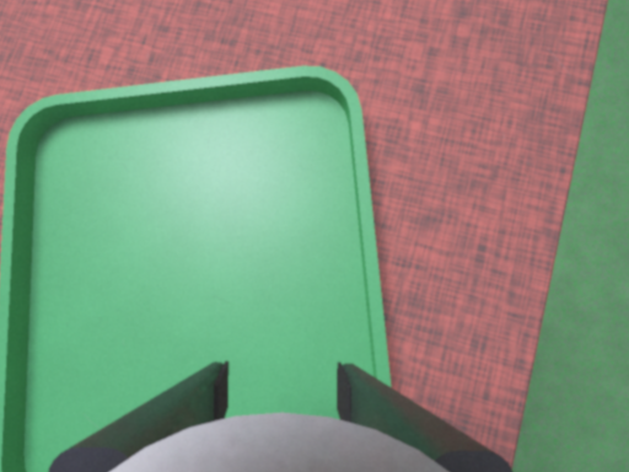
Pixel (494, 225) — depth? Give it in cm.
23.3 centimetres

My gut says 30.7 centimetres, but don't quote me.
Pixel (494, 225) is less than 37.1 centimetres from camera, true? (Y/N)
Y

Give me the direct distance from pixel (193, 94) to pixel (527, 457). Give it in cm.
123.7 centimetres

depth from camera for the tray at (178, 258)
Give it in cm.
23 centimetres

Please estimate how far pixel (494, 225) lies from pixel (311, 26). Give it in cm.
16.9 centimetres

